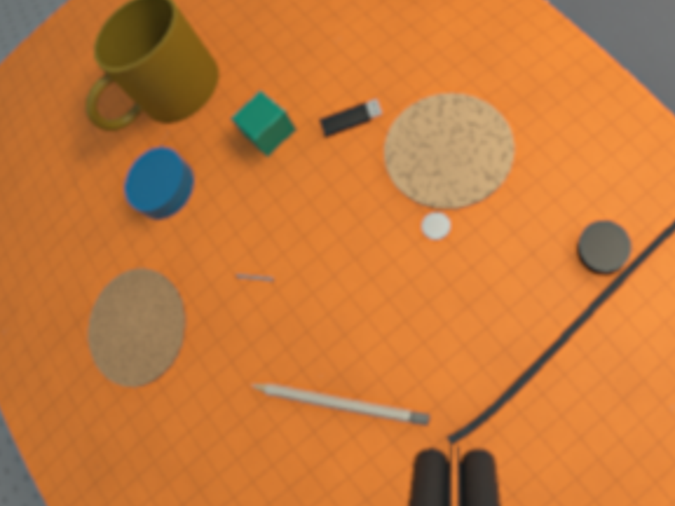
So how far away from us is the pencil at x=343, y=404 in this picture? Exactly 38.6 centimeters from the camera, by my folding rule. 38.6 centimeters
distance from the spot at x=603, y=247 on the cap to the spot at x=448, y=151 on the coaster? 13.2 centimeters
